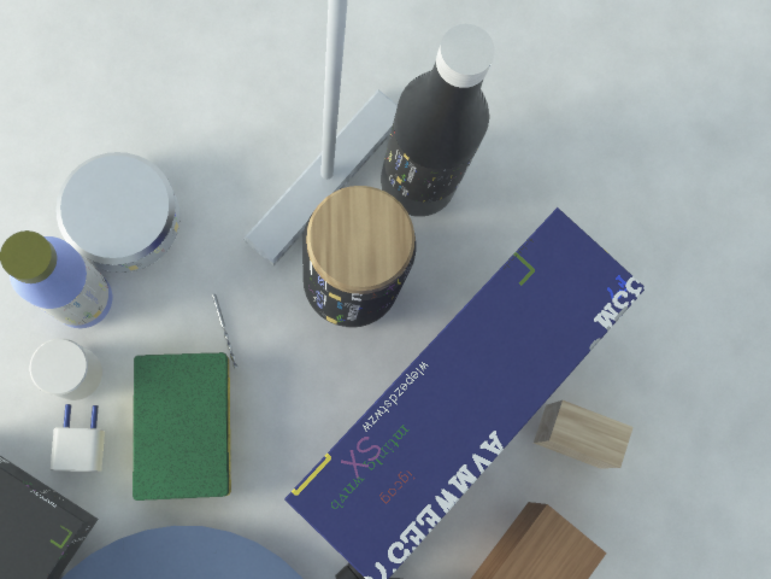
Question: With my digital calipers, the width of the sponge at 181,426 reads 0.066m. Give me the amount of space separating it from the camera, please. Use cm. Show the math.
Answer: Physical size = 6.6 cm (as stated)
Opposite edges: (134, 426), (229, 426)
Size in pixels = 229 - 134 = 95 px
Focal length ≈ 940 px
Distance = focal length * physical size / size in pixels = 940 * 6.6 / 95 = 65.3 cm
